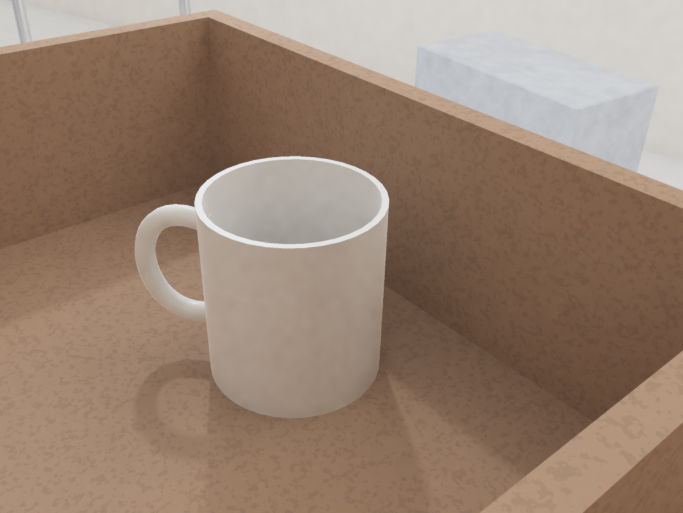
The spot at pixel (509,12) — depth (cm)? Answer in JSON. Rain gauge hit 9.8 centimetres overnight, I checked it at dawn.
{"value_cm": 262.8}
